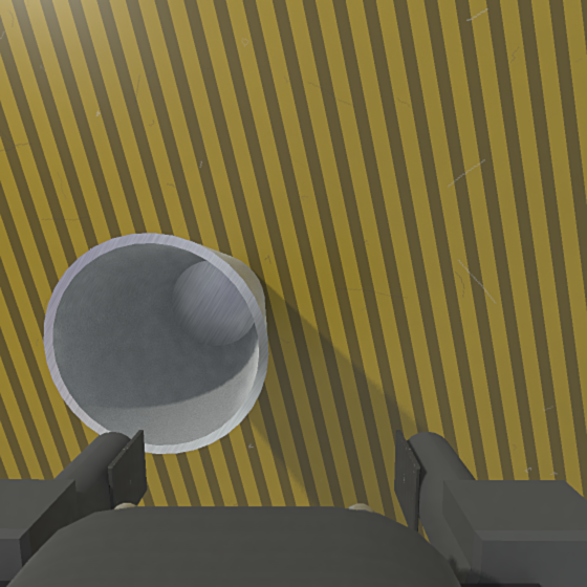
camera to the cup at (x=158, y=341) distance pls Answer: 0.178 m.
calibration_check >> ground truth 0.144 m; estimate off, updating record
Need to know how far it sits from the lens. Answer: 0.144 m.
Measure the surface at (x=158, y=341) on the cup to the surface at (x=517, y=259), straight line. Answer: 0.142 m.
